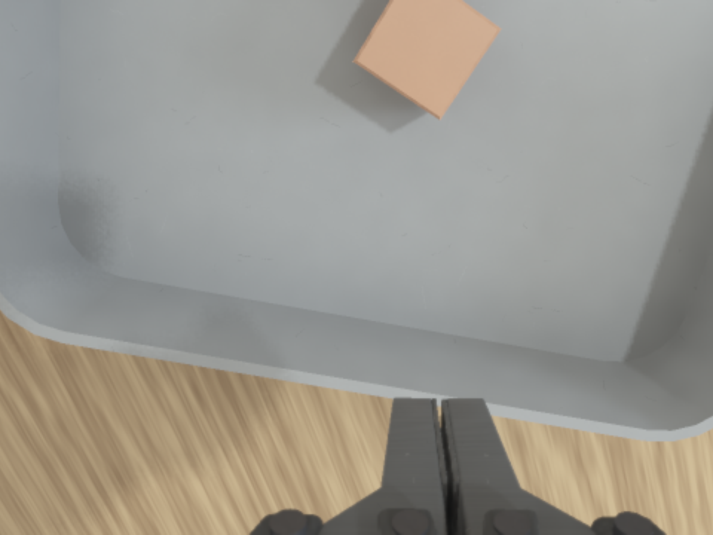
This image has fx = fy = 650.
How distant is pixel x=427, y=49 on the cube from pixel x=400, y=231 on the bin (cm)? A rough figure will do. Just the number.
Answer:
8
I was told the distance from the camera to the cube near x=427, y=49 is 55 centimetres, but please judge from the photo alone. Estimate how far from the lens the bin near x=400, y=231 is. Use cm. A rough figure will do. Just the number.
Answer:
26
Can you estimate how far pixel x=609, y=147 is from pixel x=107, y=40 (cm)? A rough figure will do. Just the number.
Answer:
19
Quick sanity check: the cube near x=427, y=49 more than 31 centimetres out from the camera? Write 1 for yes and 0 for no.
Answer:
0
